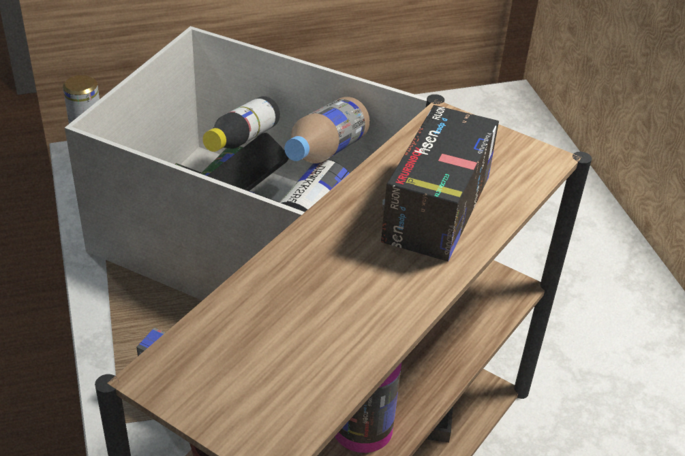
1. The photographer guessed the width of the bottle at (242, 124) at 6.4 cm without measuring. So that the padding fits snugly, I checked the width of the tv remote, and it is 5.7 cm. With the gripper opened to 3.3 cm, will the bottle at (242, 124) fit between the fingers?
No.
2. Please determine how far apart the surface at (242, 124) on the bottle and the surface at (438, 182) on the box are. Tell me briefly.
About 56.7 cm, straight-line.
